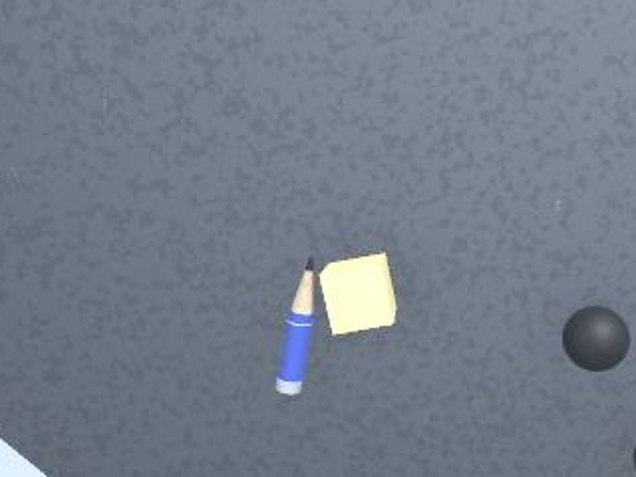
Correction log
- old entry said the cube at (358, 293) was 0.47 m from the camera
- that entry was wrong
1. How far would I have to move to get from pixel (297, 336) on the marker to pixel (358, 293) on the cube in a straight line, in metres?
0.059 m
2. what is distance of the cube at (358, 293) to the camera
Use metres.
0.349 m
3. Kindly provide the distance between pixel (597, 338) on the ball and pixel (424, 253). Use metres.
0.122 m
